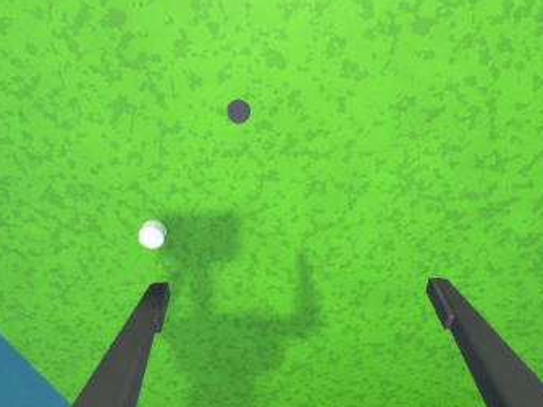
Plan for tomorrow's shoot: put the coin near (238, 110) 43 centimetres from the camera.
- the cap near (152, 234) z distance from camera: 44.6 centimetres
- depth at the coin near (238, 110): 38.6 centimetres
